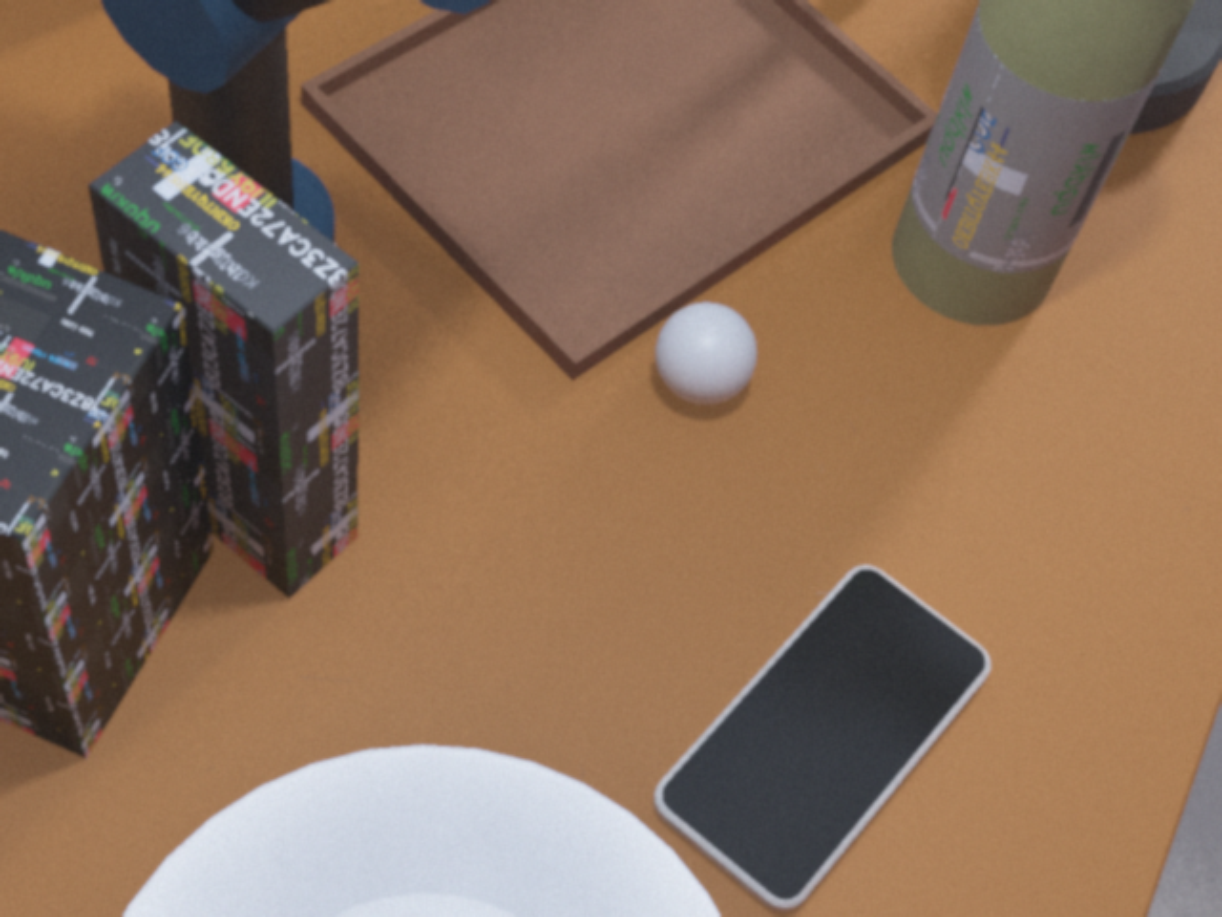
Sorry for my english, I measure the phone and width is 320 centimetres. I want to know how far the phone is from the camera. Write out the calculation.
320 centimetres can't be right, so I'll go by the picture.
Physical span ≈ 6.8 cm
Edges: (755, 678), (892, 791)
Span in the image = √((892 - 755)² + (791 - 678)²) = 178 px
Focal length ≈ 1980 px
Distance from the camera = focal length · physical span / span in the image = 1980 · 6.8 / 178 = 75.6 cm
